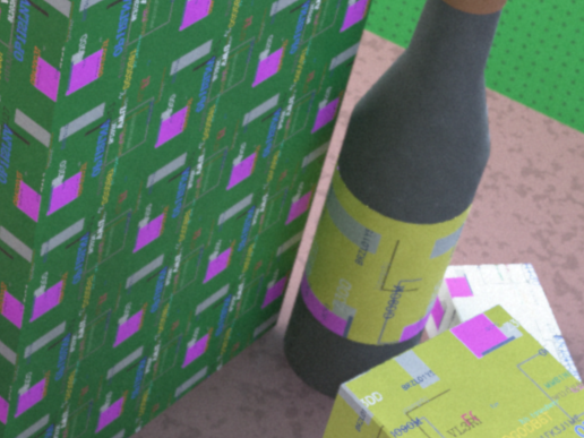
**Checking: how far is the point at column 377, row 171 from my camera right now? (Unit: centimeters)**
75.9 centimeters.

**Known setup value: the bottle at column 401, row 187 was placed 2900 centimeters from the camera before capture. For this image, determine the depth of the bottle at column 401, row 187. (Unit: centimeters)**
I think there's been a mix-up: it looks like 75.8 centimeters, not 2900 centimeters.

